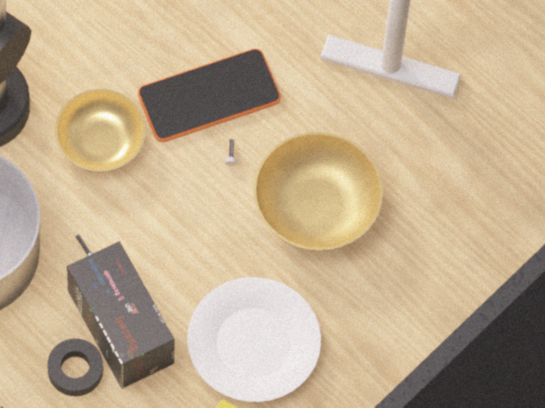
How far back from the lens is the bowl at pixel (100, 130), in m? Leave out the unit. 4.21
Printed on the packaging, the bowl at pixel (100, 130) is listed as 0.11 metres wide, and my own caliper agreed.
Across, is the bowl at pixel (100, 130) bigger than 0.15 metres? No.
